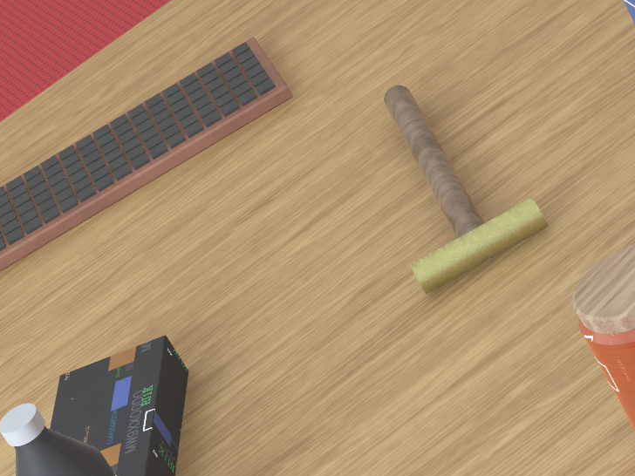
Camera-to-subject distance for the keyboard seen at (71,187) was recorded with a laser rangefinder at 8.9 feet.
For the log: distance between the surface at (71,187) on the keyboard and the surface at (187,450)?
Straight line: 1.6 feet.
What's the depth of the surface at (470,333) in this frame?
It's 7.3 feet away.
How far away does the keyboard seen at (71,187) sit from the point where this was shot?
It's 8.9 feet.
